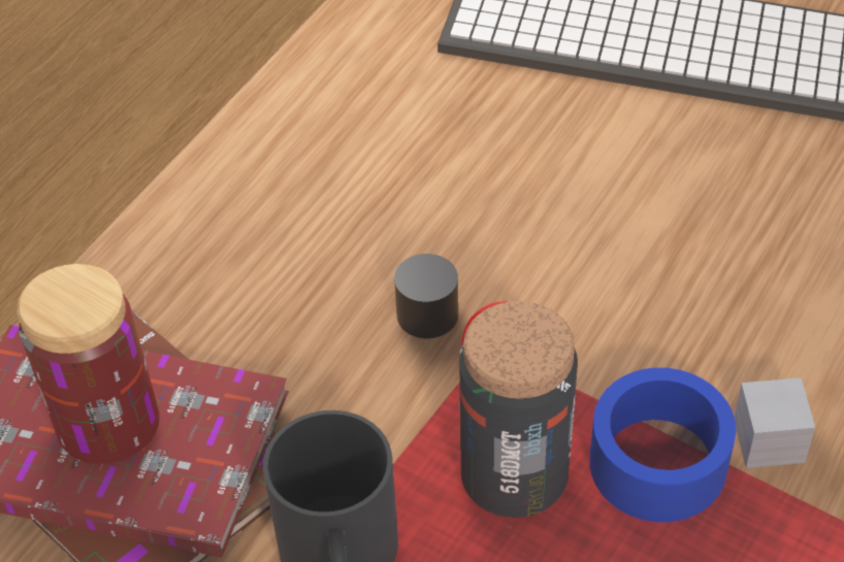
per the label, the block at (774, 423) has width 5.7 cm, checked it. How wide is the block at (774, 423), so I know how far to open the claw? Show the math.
True span: about 5.7 cm (from the question)
No estimate is needed, so the answer is 5.7 cm.
